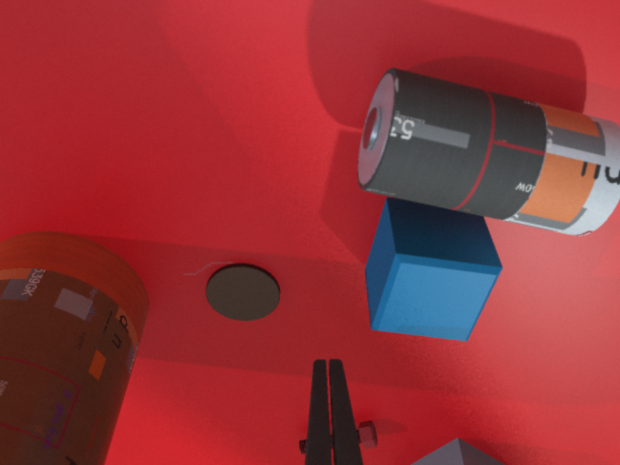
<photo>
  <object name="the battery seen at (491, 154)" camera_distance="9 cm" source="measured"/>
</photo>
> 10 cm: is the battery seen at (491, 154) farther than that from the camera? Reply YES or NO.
NO
